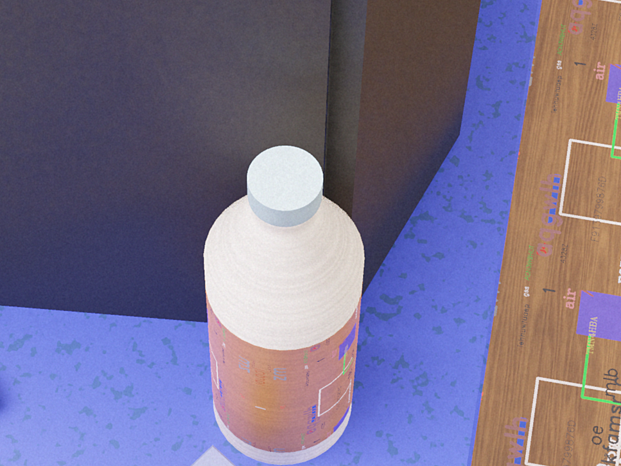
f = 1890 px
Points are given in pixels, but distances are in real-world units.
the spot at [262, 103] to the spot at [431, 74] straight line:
5 inches.
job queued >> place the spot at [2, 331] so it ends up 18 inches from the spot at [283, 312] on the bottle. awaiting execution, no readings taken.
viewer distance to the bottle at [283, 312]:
31 inches.
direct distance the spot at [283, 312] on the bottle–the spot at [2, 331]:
9 inches.
